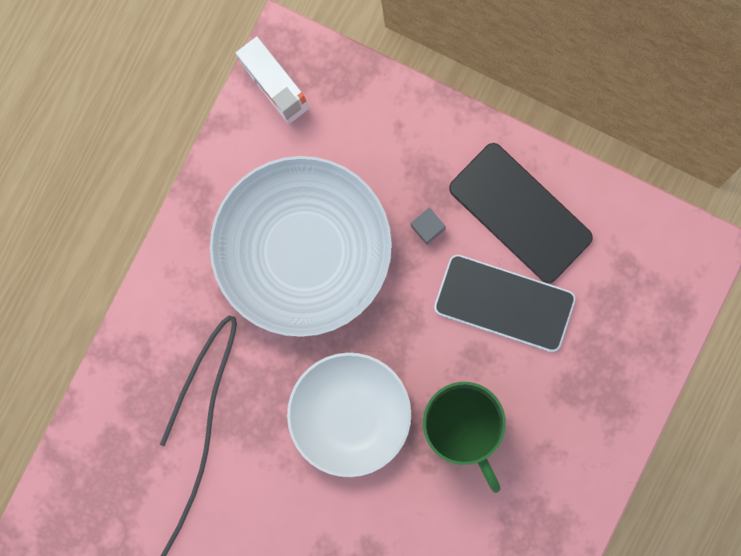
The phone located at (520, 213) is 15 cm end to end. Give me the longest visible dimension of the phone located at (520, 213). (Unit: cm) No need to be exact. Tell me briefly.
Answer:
Using the given value, 15 cm.
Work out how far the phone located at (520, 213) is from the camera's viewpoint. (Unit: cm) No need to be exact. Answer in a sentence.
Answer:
The camera is 164 cm from the phone located at (520, 213).
